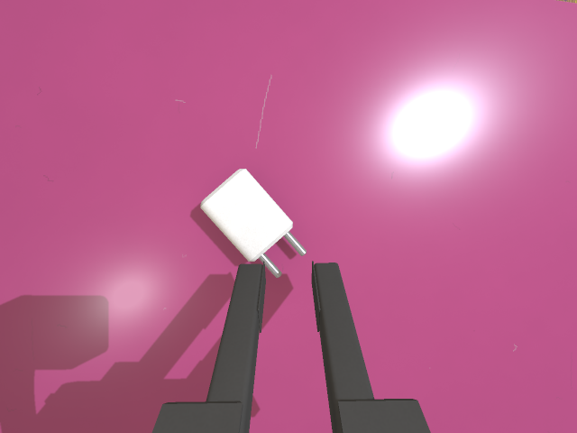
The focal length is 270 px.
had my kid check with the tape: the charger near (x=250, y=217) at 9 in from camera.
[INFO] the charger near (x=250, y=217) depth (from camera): 9 in
